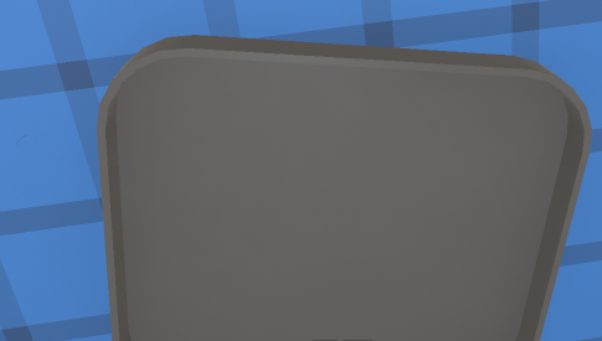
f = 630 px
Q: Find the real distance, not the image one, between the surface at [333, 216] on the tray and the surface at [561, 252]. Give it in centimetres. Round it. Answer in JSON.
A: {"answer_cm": 9}
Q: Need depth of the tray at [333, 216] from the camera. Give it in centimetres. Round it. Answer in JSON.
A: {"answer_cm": 25}
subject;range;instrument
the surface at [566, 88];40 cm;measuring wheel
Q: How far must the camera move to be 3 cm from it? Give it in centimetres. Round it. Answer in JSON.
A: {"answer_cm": 37}
